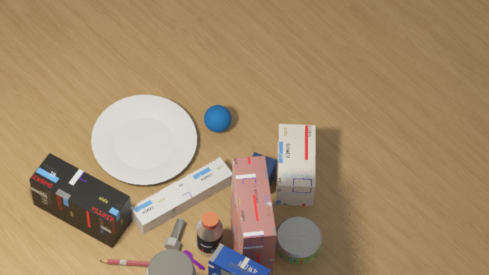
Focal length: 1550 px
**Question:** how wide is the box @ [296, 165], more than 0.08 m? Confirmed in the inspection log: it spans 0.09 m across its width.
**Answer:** yes

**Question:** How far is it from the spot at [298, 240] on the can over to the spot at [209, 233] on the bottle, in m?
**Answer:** I get 0.22 m.

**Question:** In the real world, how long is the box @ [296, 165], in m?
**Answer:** 0.19 m.

